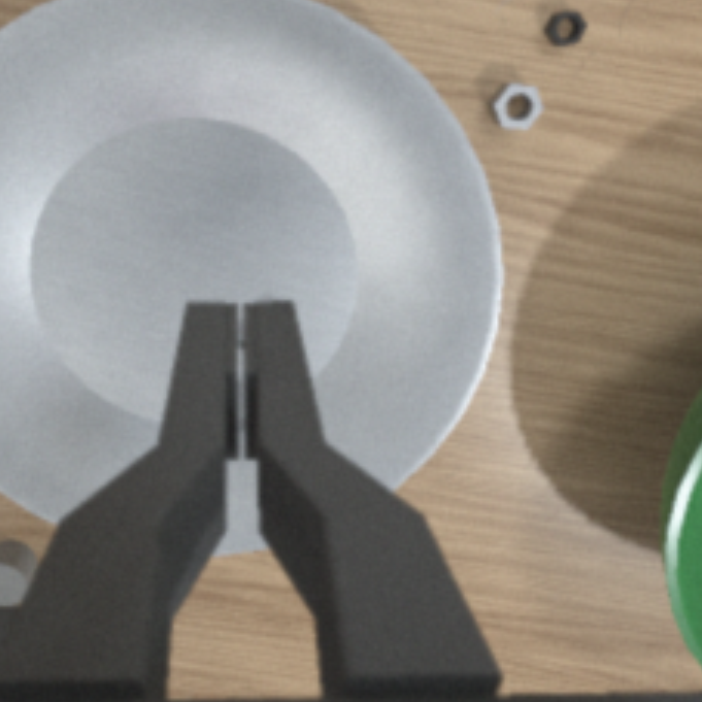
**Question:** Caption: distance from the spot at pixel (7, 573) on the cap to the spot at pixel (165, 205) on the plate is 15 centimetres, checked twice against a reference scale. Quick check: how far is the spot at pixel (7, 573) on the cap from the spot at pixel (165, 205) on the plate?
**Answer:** Straight line: 15 centimetres.

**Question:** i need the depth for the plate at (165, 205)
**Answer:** 19.8 centimetres from the camera.

